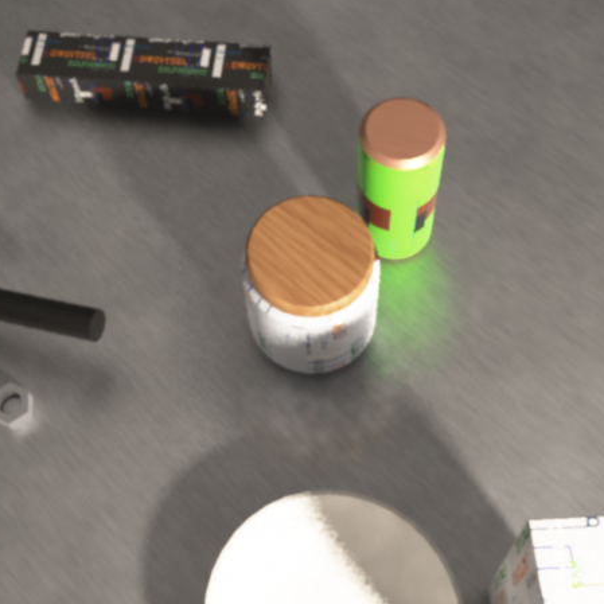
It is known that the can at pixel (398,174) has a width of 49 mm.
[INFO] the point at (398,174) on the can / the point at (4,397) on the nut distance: 305 mm
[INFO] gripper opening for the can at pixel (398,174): 49 mm
